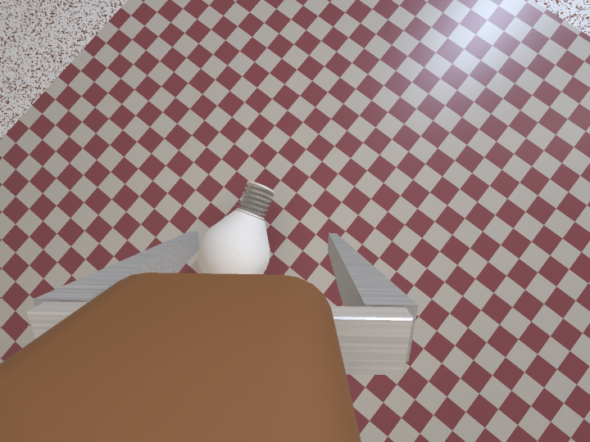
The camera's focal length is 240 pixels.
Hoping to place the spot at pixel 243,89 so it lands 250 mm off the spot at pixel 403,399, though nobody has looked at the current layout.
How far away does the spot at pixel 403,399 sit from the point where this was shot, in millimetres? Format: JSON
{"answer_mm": 207}
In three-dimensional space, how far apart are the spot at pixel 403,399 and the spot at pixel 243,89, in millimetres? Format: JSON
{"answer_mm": 325}
